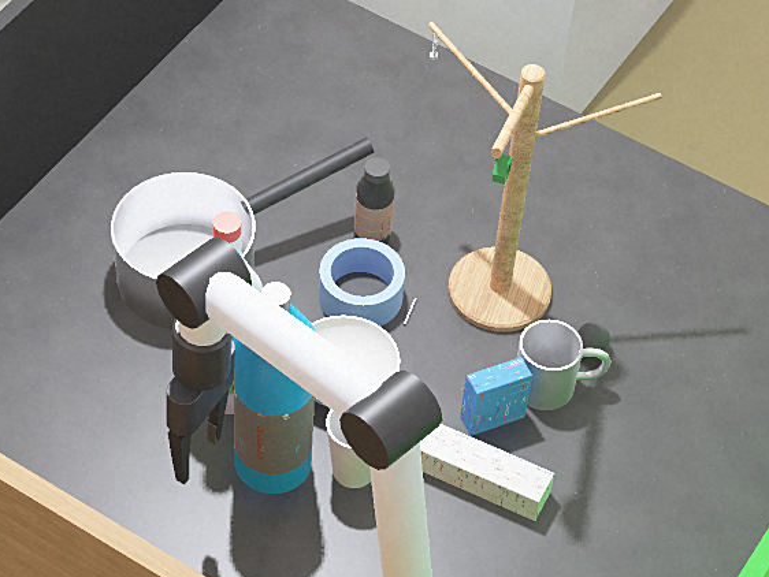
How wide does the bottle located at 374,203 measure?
~0.04 m
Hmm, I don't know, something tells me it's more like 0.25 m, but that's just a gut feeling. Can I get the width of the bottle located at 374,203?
~0.04 m
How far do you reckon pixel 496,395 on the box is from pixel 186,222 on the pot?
~0.47 m
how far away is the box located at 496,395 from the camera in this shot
~2.36 m
